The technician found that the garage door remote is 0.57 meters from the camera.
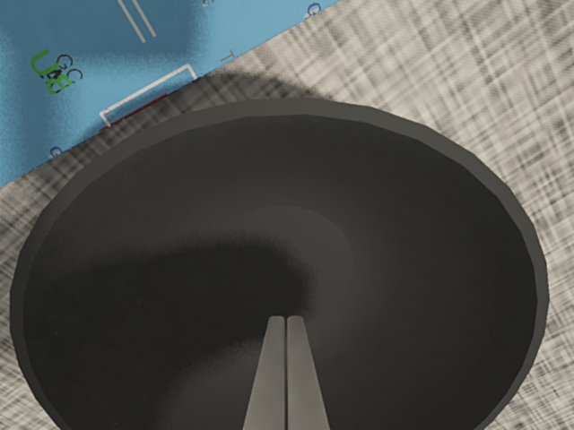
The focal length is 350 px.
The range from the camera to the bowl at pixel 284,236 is 0.126 meters.
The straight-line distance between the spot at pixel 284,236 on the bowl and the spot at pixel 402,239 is 0.041 meters.
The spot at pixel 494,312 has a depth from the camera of 0.102 meters.
